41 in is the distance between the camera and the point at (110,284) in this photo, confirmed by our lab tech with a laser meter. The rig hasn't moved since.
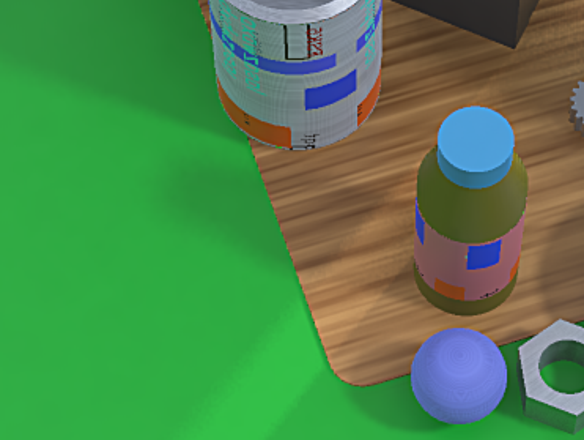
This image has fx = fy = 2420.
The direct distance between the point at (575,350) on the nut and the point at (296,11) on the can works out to 7 in.
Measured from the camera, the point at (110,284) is 41 in away.
